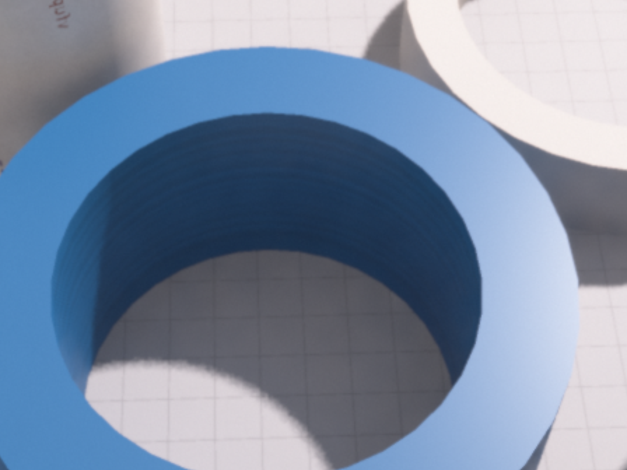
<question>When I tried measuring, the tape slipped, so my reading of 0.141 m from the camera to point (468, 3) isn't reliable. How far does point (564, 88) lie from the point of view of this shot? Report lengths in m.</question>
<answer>It's about 0.335 m away.</answer>
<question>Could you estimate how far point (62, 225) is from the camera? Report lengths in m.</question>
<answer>Its depth is about 0.253 m.</answer>
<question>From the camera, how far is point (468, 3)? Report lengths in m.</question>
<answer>0.35 m, roughly.</answer>
